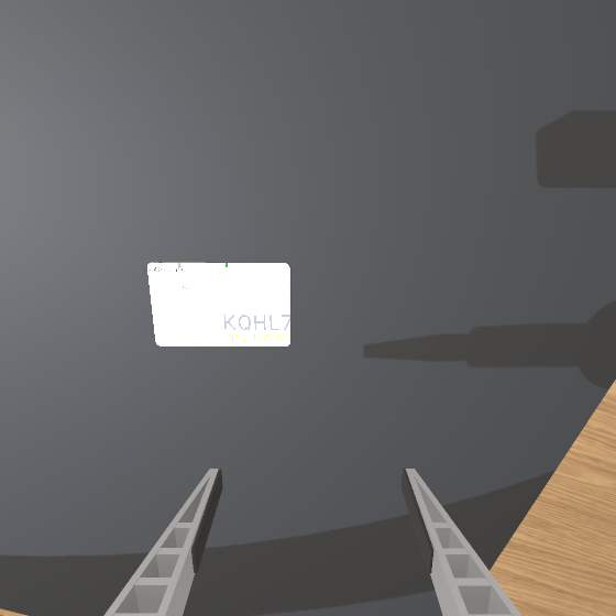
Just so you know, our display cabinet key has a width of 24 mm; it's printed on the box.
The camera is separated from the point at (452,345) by 253 mm.
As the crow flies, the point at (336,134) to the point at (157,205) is 109 mm.
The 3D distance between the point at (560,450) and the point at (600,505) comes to 1282 mm.
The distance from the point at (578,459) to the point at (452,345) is 1222 mm.
